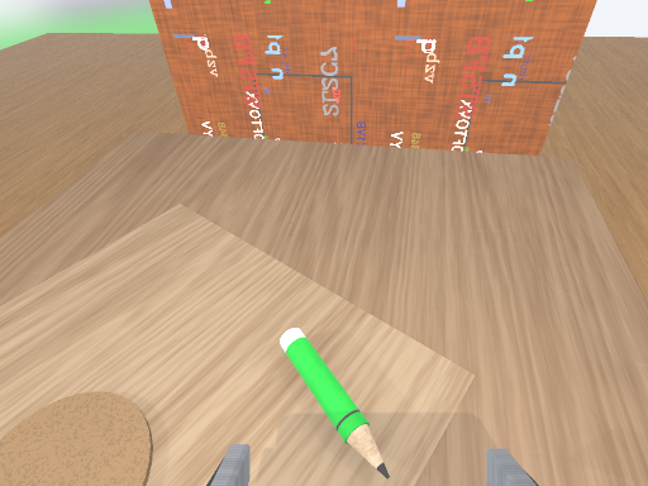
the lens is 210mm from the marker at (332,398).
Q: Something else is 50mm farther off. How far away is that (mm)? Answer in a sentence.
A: It works out to 260mm.
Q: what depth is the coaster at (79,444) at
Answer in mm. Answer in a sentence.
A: It's 209mm away.
